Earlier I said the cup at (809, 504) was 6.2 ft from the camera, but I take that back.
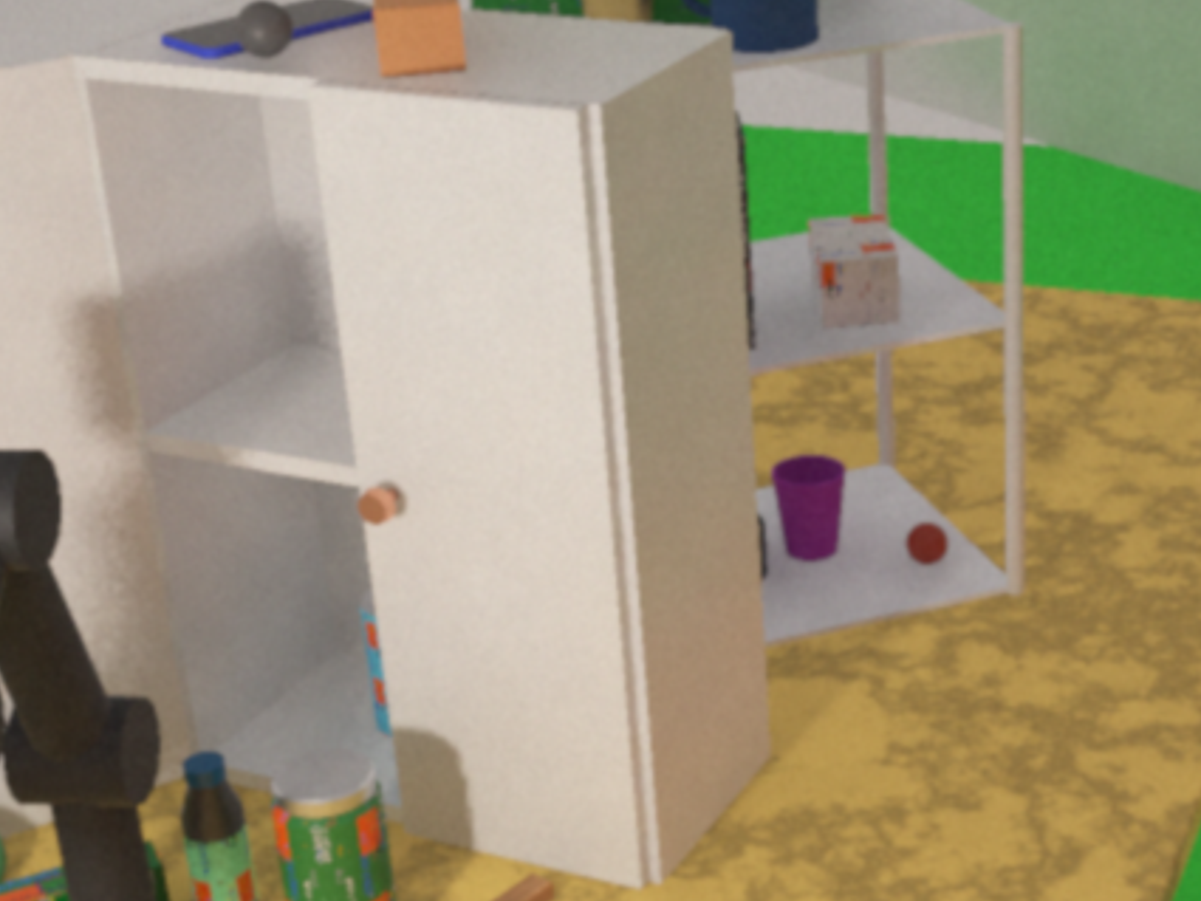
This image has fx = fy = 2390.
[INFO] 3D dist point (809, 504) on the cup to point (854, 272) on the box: 0.8 ft
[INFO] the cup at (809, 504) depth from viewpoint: 7.2 ft
